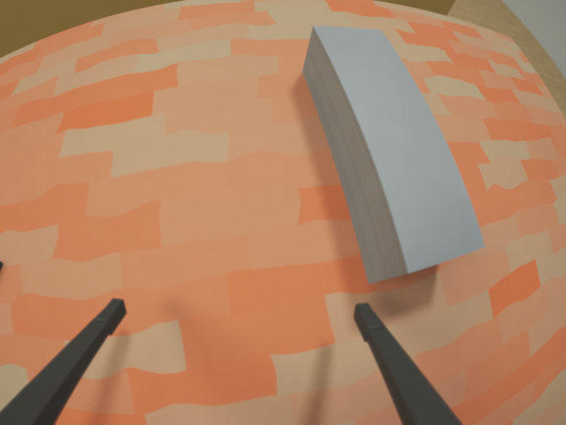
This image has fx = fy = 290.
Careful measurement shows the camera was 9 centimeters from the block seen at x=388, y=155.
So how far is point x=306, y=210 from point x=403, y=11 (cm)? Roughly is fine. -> 19 centimeters
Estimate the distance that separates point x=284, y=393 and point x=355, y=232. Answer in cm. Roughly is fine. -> 7 centimeters
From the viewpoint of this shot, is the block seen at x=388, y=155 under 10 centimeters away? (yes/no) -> yes
